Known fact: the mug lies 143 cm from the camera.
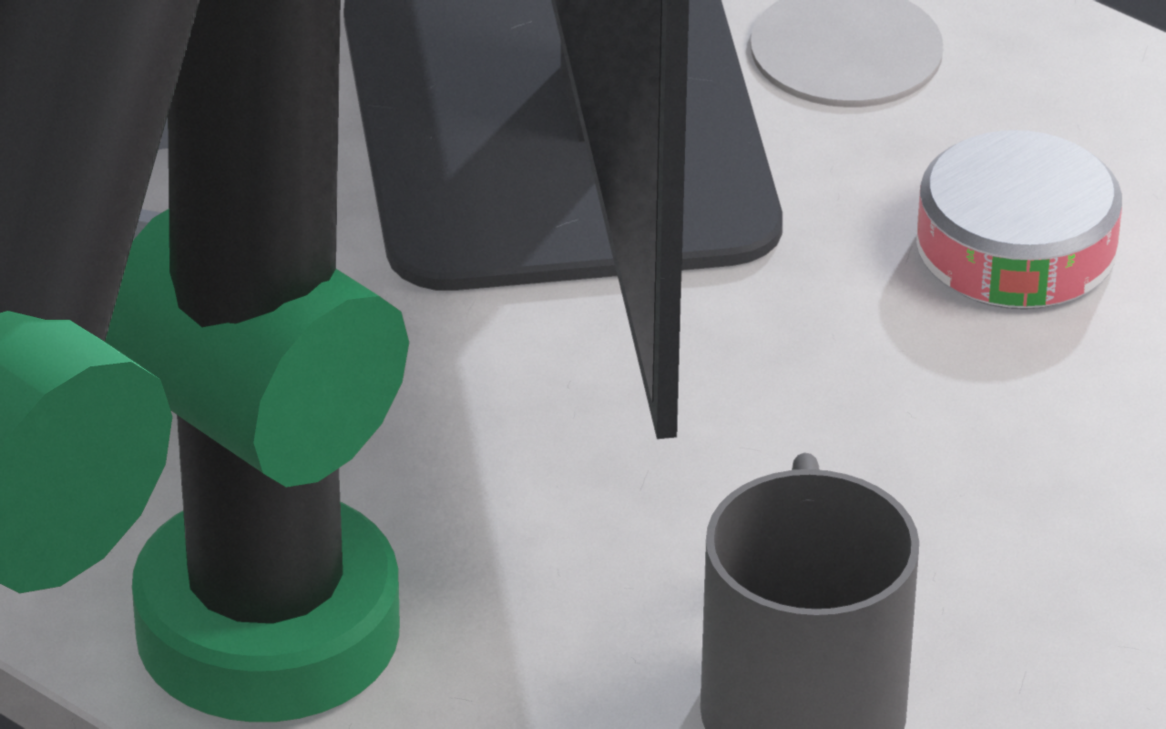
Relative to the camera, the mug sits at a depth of 143 cm.
